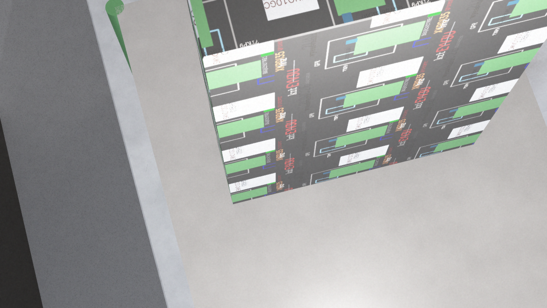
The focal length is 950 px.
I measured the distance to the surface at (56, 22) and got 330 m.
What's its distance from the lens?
I think there's been a mix-up: it looks like 2.241 m, not 330 m.
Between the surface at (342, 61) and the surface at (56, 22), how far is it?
about 1.842 m
